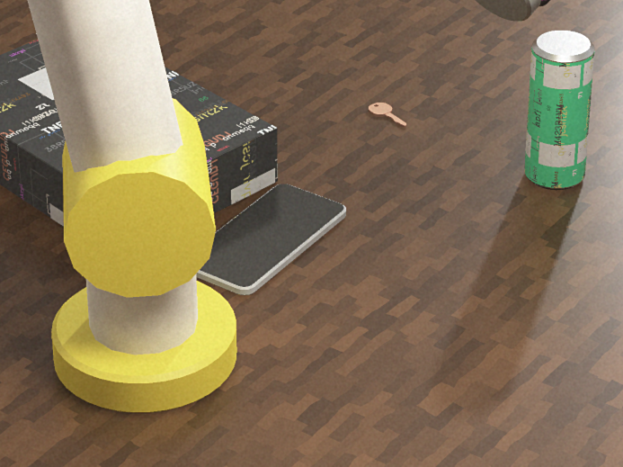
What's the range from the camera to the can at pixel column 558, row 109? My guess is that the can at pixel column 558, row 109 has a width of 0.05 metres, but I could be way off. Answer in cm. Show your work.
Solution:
Physical size: about 5.2 cm
Opposite edges: (528, 108), (589, 112)
Apparent size = sqrt((589 - 528)^2 + (112 - 108)^2) = 61 px
Focal length: about 2060 px
Depth = focal length * physical size / apparent size = 2060 * 5.2 / 61 = 175.6 cm
